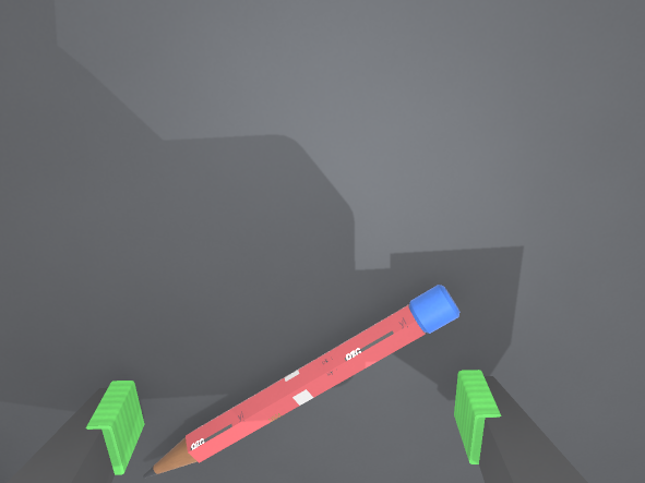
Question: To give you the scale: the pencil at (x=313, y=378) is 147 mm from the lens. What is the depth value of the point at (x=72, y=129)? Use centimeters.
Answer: ~12.6 cm

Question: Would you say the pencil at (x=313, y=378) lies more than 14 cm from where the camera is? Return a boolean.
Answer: True

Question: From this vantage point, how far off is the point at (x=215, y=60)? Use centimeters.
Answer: ~12.1 cm

